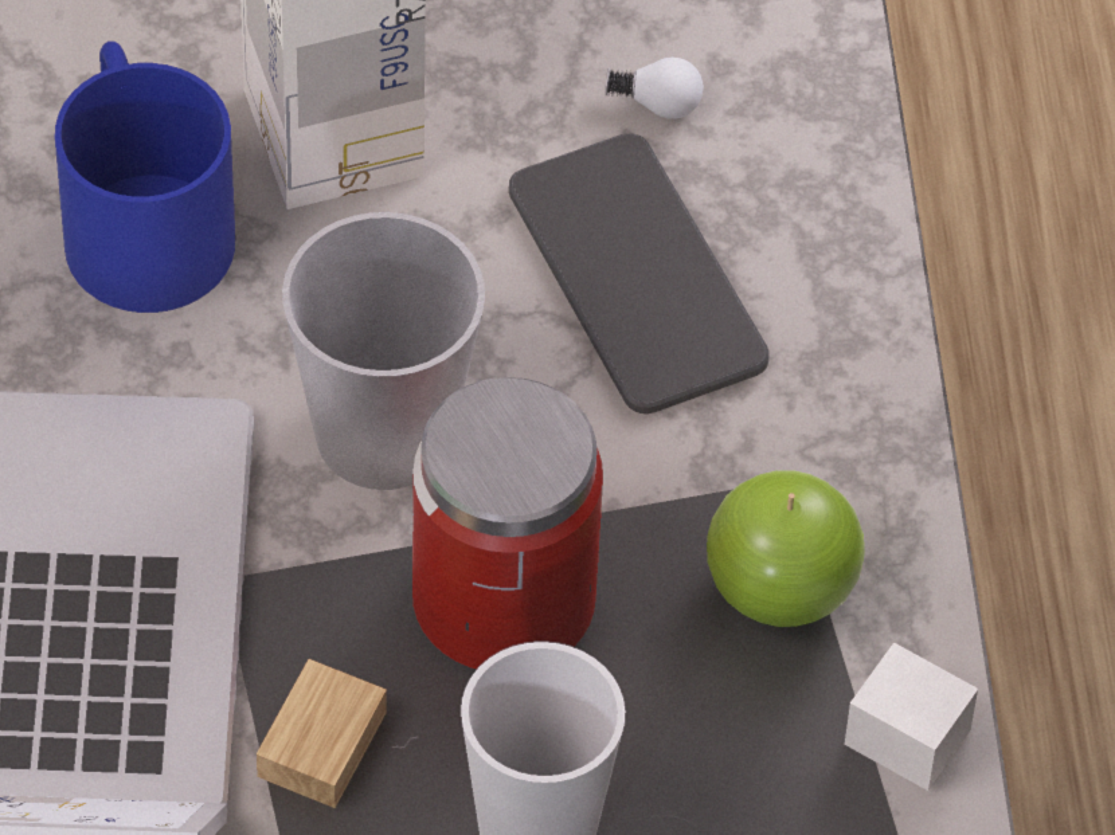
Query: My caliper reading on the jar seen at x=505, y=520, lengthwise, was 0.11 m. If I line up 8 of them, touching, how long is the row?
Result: That would be 0.88 m.
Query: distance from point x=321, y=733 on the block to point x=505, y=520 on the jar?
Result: Between point x=321, y=733 on the block and point x=505, y=520 on the jar, the distance is 0.12 m.
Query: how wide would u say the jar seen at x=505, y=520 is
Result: The true width of the jar seen at x=505, y=520 is 0.07 m.
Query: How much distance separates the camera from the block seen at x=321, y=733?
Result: The depth at the block seen at x=321, y=733 is 1.99 m.
